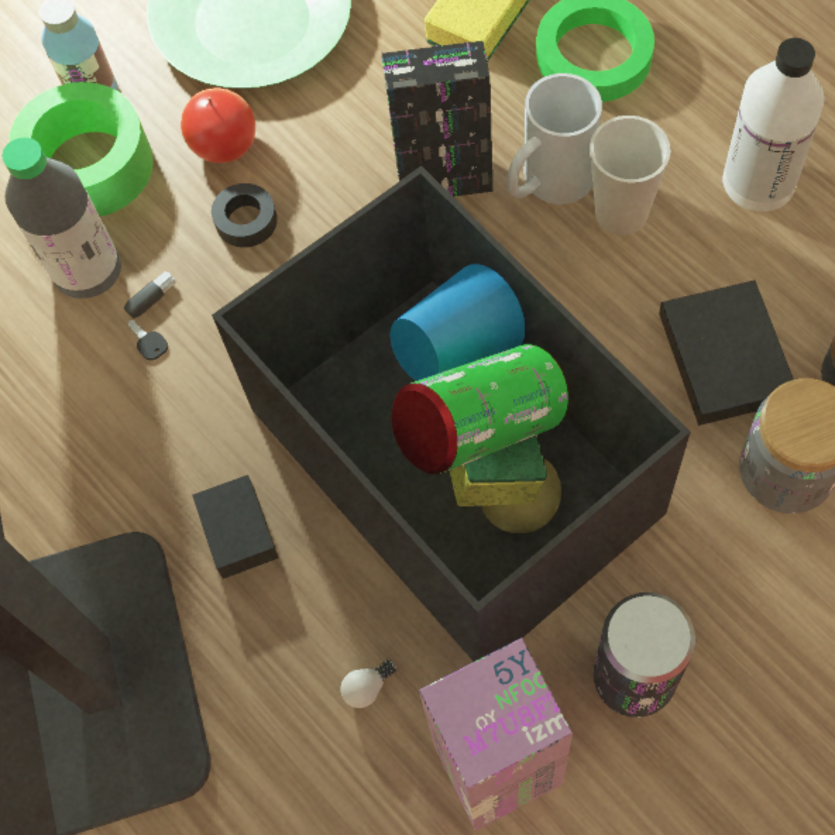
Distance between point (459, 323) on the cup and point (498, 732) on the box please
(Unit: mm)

Roughly 317 mm.

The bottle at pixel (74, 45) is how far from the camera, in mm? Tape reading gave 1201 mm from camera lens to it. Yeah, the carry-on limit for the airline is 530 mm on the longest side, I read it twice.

According to the information above, 1201 mm.

